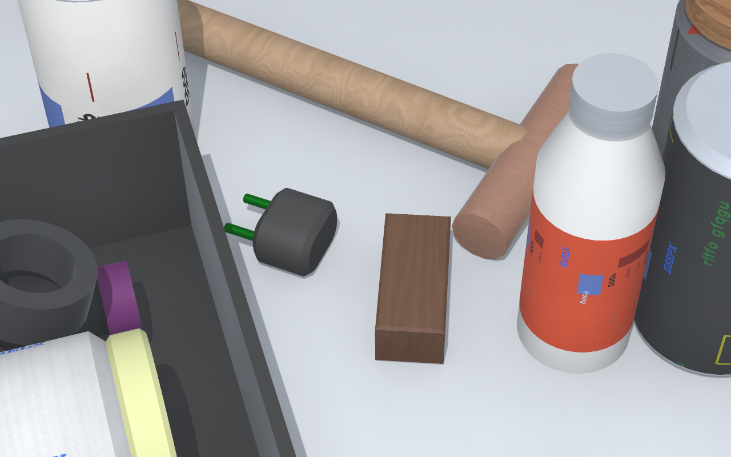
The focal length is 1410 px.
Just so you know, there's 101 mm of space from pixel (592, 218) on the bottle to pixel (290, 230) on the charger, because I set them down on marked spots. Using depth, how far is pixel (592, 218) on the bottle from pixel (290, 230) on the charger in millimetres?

101 mm.

